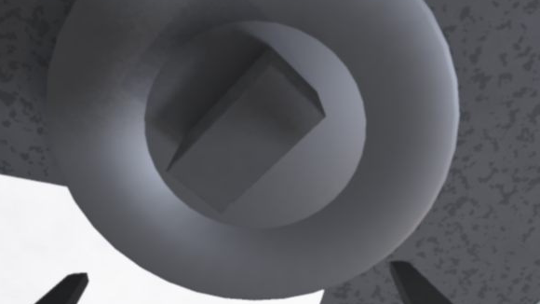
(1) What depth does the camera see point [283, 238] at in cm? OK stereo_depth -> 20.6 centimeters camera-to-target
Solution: 20.6
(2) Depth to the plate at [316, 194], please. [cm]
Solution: 19.8
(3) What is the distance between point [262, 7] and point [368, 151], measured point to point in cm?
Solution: 7.8
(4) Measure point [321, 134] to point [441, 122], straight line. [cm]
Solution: 5.1
